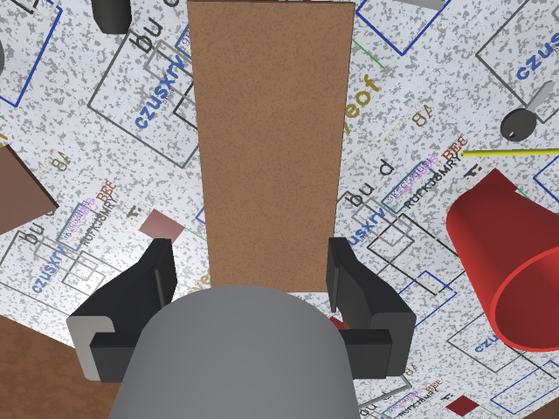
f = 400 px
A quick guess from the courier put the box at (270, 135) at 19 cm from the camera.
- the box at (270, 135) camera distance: 24 cm.
